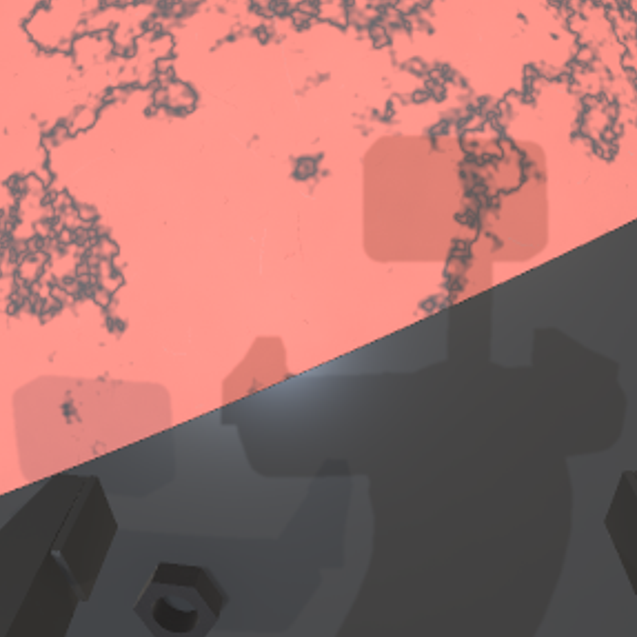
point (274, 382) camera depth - 21 centimeters.
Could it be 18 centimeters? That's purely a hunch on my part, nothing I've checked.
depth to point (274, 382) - 21 centimeters.
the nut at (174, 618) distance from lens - 21 centimeters.
